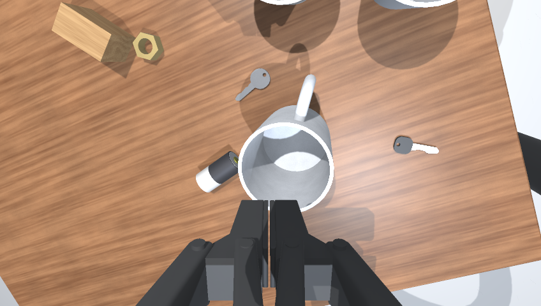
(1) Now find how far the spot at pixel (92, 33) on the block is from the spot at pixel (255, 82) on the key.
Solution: 16.8 cm
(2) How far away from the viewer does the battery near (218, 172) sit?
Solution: 35.6 cm
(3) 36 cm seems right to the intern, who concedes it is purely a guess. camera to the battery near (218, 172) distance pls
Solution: 35.6 cm
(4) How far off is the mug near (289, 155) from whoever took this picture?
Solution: 36 cm
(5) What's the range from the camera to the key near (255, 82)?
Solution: 34.5 cm
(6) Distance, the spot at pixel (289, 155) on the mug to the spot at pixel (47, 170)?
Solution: 32.2 cm
